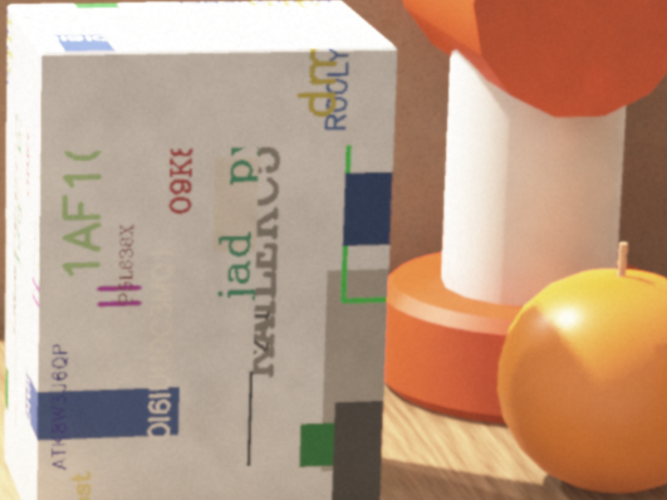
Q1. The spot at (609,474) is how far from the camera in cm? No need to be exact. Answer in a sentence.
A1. The depth is 99 centimetres.

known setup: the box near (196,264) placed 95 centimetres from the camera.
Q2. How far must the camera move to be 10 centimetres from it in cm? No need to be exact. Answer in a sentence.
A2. That comes to 85 centimetres.

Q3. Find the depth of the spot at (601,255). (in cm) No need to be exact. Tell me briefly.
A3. Depth: 109 centimetres.

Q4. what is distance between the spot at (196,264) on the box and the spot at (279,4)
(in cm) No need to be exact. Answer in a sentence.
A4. It comes to 10 centimetres.

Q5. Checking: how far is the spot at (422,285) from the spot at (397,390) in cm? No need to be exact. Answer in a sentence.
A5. It comes to 4 centimetres.

